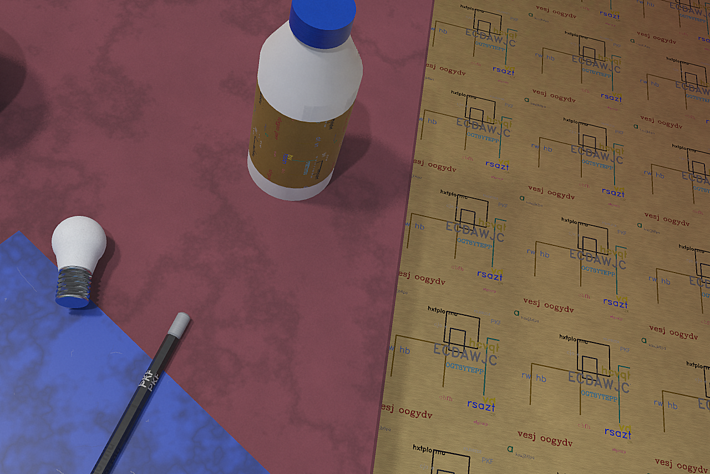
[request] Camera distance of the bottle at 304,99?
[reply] ~37.8cm
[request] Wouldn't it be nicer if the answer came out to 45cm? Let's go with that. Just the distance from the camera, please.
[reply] ~37.8cm
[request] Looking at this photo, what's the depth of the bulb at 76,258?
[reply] ~39.8cm
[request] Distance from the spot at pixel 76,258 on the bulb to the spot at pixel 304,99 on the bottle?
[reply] ~14.4cm
